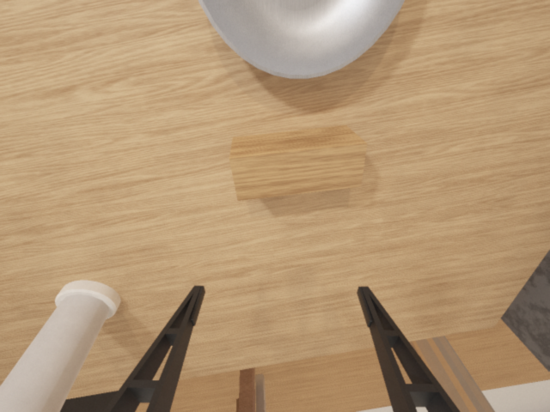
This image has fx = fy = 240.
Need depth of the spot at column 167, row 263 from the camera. About 0.39 metres
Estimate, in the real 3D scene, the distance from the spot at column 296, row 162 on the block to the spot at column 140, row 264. About 0.31 metres
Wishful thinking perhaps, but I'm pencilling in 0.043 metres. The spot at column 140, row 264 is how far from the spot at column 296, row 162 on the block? About 0.31 metres
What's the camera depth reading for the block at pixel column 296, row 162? About 0.242 metres
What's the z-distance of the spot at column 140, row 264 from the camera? About 0.387 metres
